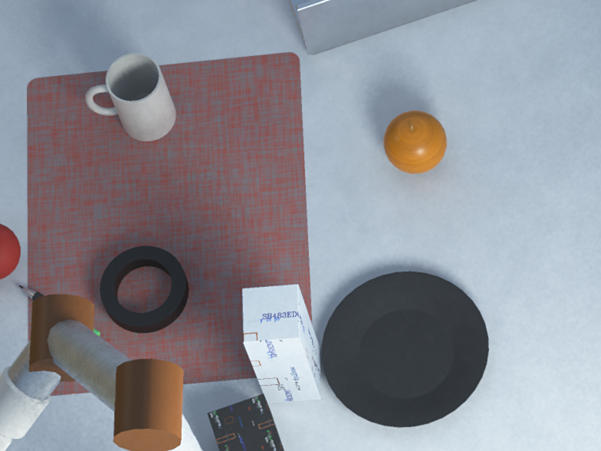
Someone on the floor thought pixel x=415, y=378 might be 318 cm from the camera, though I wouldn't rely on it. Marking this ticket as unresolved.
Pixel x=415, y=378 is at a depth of 390 cm.
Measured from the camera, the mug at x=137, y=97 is 412 cm away.
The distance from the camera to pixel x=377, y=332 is 393 cm.
